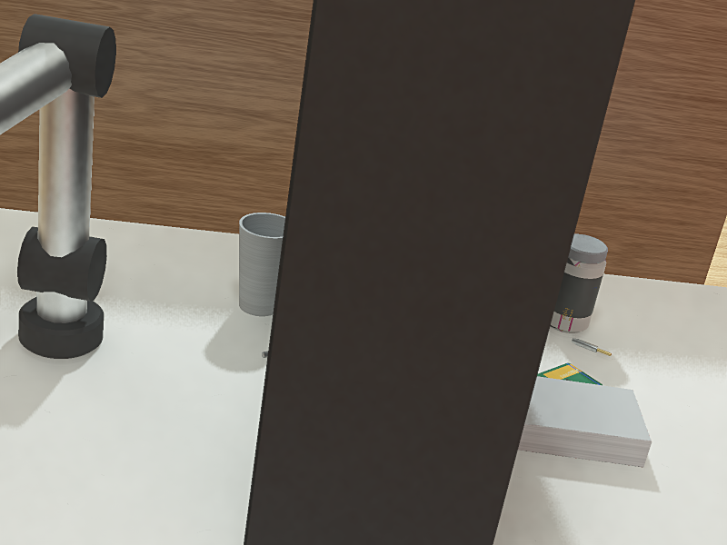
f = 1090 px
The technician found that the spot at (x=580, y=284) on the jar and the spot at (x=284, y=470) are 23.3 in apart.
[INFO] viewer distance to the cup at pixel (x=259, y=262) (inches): 49
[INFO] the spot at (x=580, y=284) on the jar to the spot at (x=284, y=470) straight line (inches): 23.3
